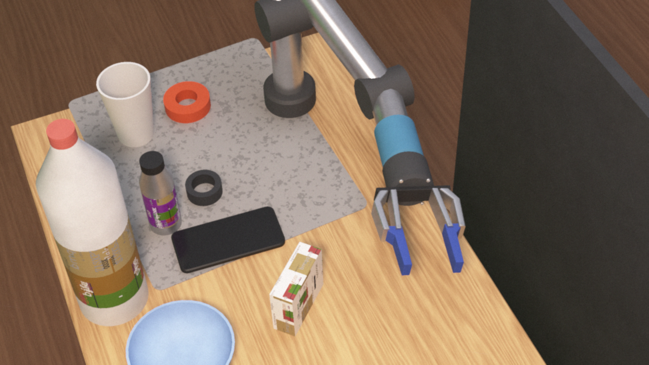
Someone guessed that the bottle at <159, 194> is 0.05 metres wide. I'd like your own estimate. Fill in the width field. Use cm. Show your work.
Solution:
Distance from the camera ≈ 136.6 cm
Edge pixels: (142, 197), (175, 188)
Size in pixels = √((175 - 142)² + (197 - 188)²) = 34 px
Focal length ≈ 1070 px
True size = distance from the camera × size in pixels / focal length = 136.6 × 34 / 1070 = 4.3 cm
